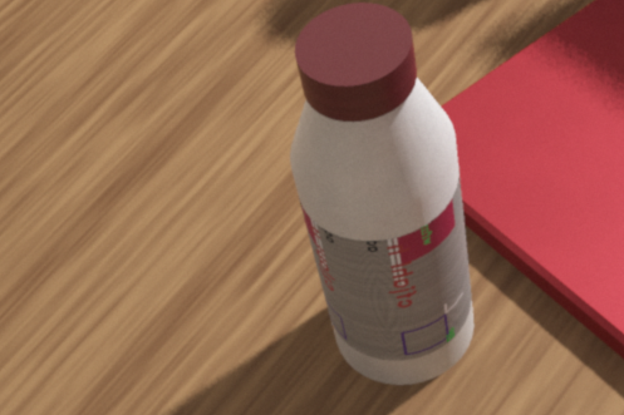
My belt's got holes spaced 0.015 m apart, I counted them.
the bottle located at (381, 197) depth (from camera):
0.331 m
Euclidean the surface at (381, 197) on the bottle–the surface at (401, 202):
0.006 m
